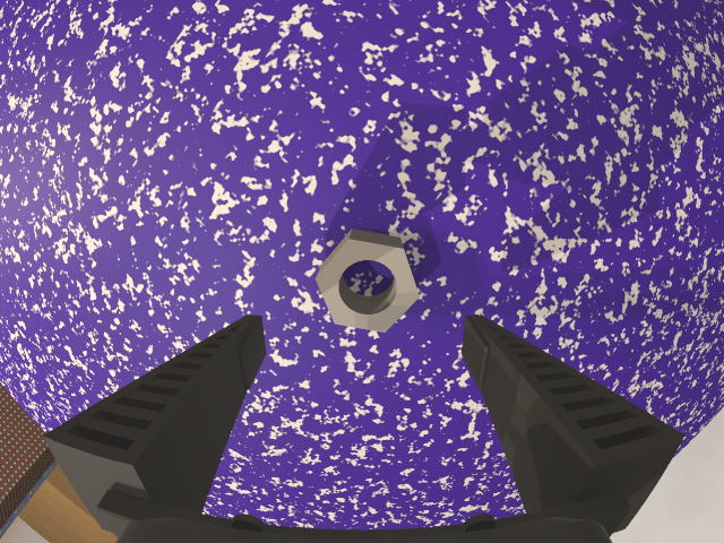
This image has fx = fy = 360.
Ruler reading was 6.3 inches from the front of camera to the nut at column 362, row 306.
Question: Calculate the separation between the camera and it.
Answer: 6.3 inches

